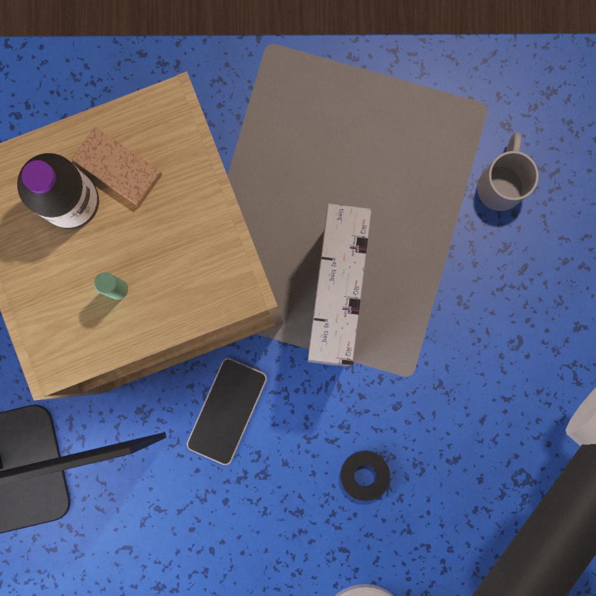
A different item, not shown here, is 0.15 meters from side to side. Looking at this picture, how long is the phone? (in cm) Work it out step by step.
Depth ≈ 173.9 cm
Edge pixels: (206, 457), (247, 365)
Apparent size = √((247 - 206)² + (457 - 365)²) = 101 px
Focal length ≈ 1200 px
Actual size = depth × apparent size / focal length = 173.9 × 101 / 1200 = 14.6 cm
